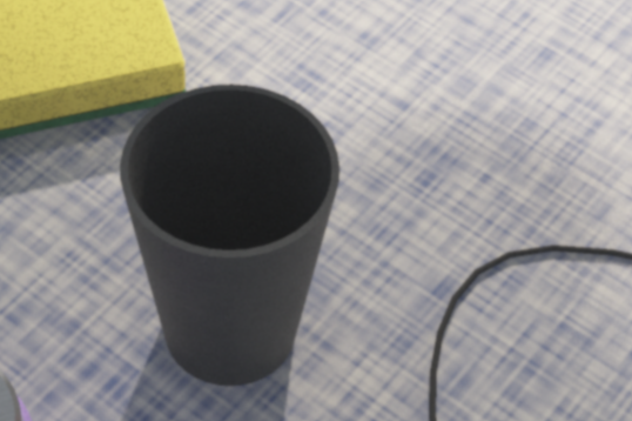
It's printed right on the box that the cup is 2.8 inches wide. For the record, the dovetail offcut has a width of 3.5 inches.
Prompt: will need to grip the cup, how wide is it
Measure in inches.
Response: 2.8

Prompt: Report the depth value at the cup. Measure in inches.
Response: 23.1

